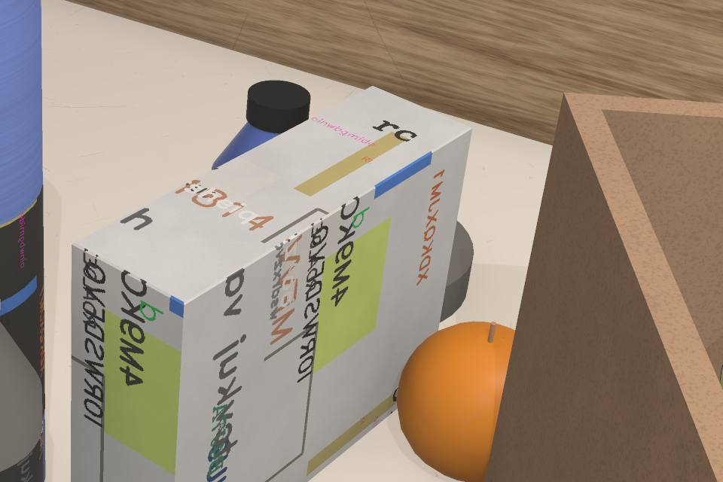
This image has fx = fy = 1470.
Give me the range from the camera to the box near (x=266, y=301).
58 cm.
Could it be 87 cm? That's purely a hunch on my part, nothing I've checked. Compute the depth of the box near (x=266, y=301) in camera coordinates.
58 cm.
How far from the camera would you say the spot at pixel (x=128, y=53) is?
104 cm.
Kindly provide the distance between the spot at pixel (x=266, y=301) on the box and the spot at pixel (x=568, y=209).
13 cm.
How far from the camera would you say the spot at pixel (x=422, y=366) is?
67 cm.
